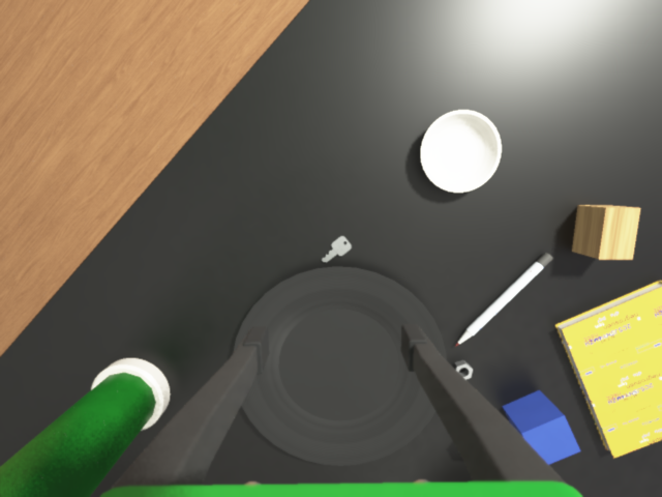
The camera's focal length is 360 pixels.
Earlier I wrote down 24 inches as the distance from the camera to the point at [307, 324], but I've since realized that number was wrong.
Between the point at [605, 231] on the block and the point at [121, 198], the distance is 44.6 inches.
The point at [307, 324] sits 17 inches from the camera.
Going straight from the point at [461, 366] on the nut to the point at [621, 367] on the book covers 7.3 inches.
